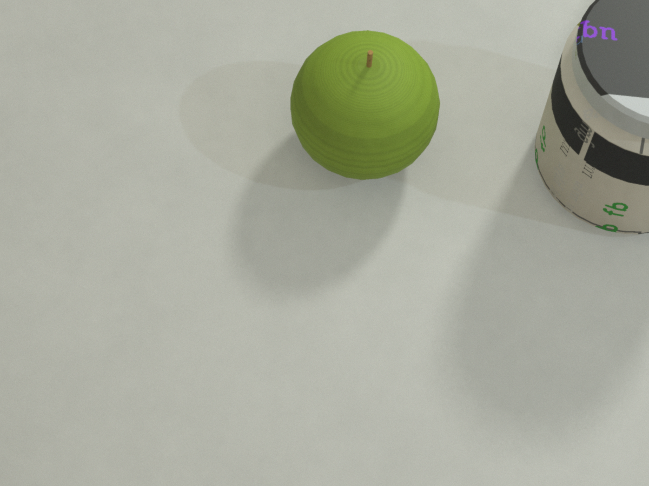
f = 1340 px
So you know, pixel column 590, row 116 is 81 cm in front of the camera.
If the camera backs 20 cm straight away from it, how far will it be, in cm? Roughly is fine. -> 101 cm
